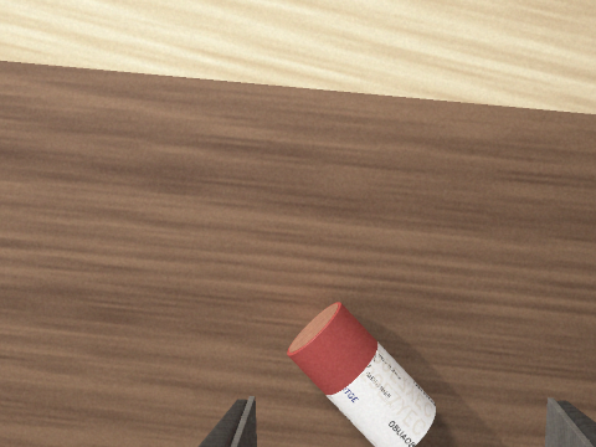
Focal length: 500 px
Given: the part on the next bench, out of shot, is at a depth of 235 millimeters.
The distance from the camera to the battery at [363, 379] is 163 millimeters.
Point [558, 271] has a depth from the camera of 177 millimeters.
